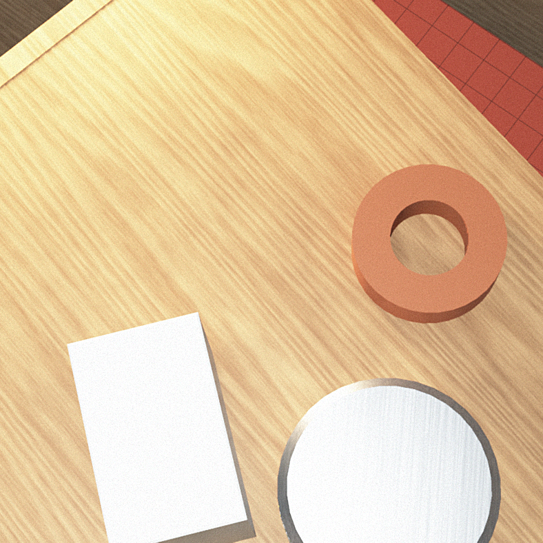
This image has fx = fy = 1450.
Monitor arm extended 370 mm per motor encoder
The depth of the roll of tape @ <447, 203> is 591 mm.
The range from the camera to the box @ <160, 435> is 516 mm.
